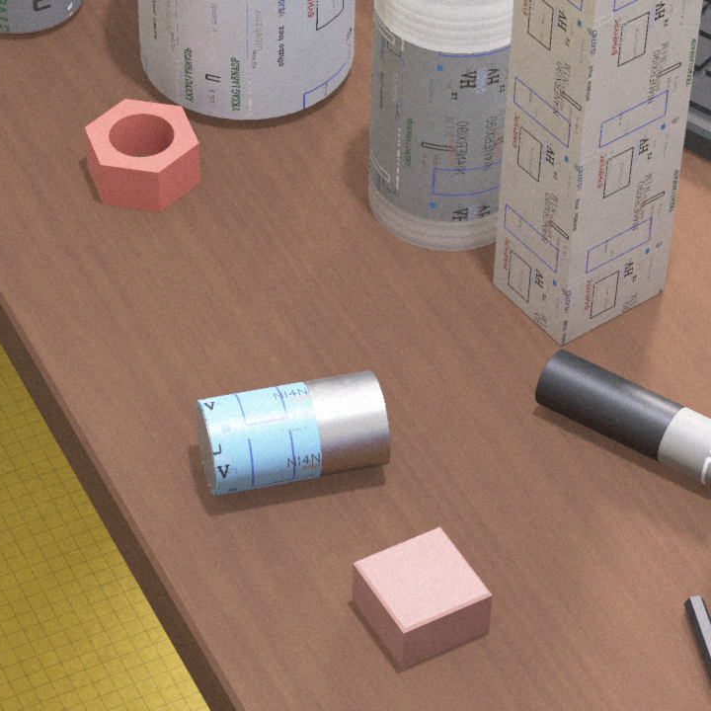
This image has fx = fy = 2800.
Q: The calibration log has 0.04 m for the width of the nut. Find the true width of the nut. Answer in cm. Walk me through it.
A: Actual span ≈ 4.0 cm (given)
Answer: 4.0 cm
